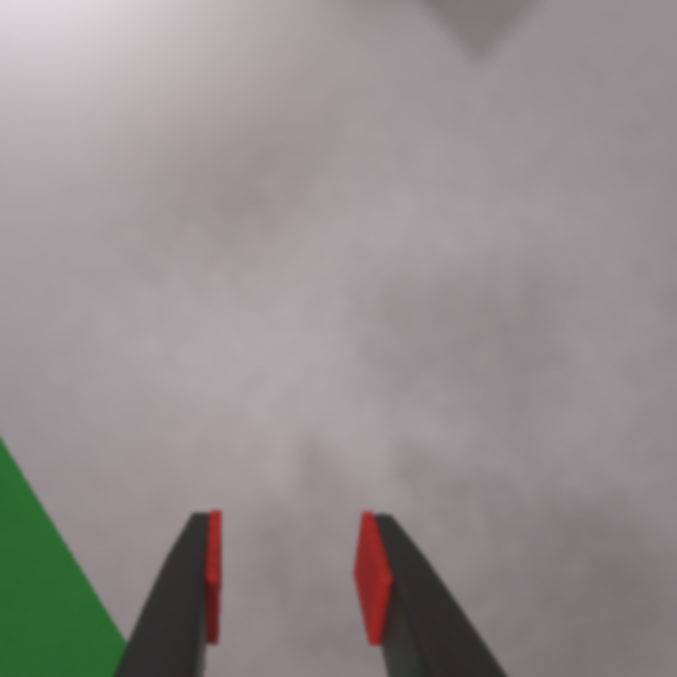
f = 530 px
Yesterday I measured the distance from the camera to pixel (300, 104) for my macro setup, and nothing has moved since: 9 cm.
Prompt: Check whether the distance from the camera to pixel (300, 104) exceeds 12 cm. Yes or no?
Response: No

